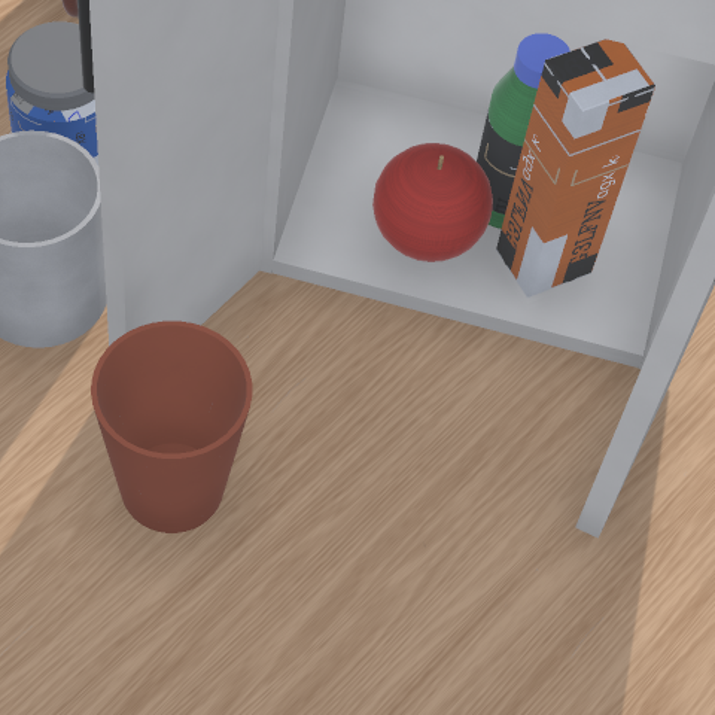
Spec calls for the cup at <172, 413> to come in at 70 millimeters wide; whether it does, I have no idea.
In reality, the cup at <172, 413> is 78 millimeters wide.
